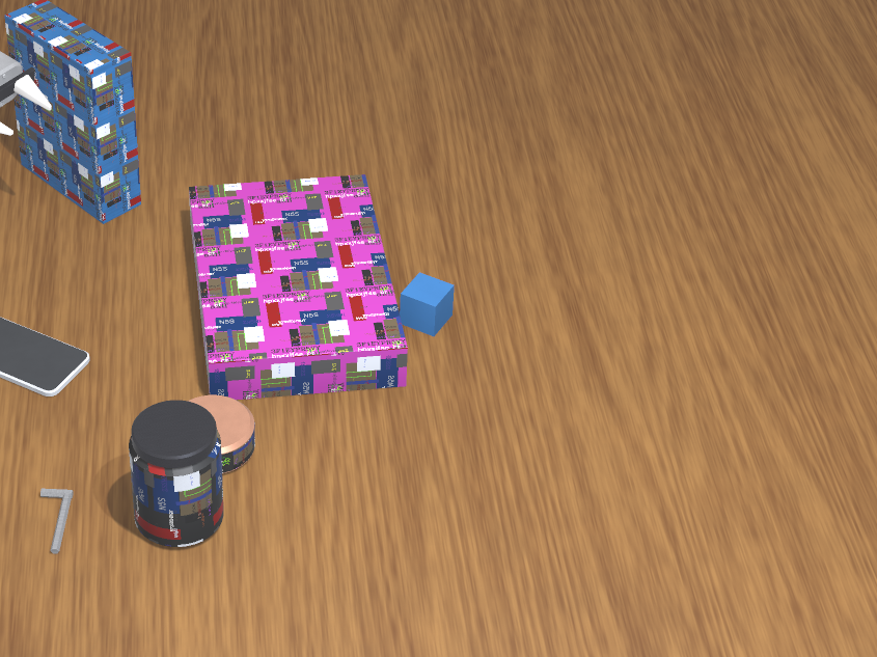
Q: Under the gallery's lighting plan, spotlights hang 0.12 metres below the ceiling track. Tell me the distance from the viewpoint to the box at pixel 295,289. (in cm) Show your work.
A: Real size ≈ 20.5 cm
Edges: (198, 294), (390, 279)
Size in pixels = √((390 − 198)² + (294 − 279)²) = 193 px
Focal length ≈ 1870 px
Distance from the camera = focal length × real size / size in pixels = 1870 × 20.5 / 193 = 198.6 cm
